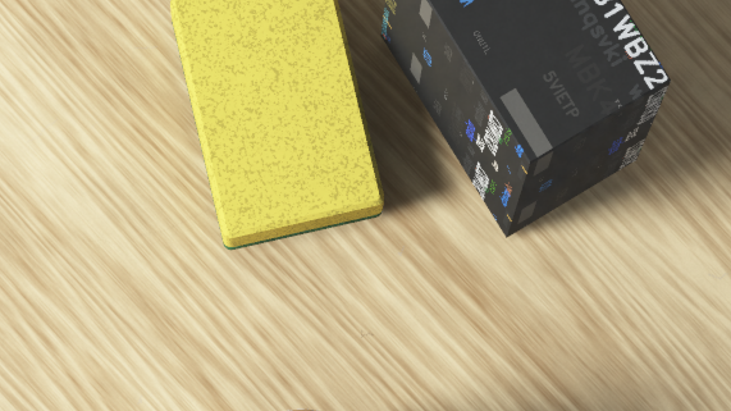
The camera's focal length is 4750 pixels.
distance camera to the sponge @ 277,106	6 feet.
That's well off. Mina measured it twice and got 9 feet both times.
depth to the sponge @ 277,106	9 feet.
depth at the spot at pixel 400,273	9 feet.
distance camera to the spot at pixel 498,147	9 feet.
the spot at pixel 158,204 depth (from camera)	9 feet.
